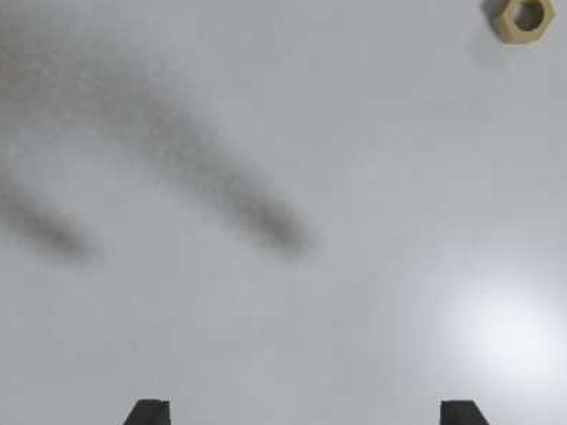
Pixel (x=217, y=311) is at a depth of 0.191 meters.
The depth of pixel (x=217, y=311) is 0.191 meters.
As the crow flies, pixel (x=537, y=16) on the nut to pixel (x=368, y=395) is 0.158 meters.
